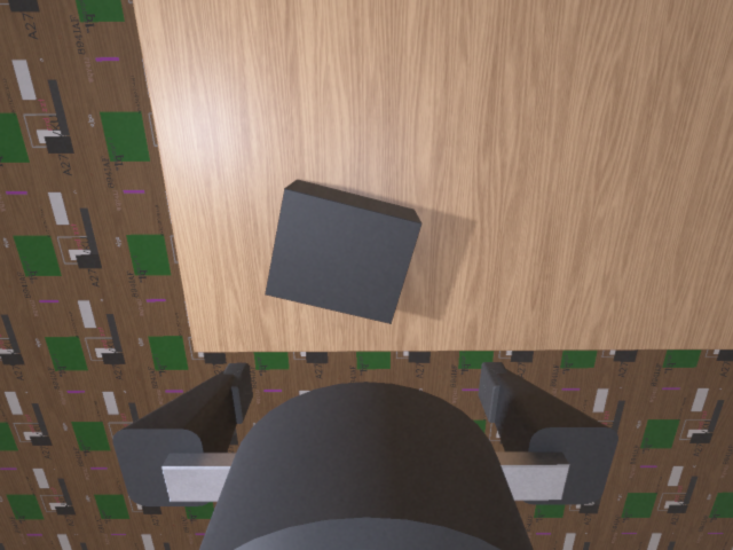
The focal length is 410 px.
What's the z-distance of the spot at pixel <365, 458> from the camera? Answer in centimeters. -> Roughly 8 cm.
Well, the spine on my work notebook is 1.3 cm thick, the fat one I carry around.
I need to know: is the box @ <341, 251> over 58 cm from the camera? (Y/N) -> N.
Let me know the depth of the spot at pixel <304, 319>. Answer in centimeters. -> Roughly 54 cm.
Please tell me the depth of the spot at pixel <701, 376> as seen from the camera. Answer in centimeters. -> Roughly 142 cm.
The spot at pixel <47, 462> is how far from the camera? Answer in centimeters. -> Roughly 157 cm.
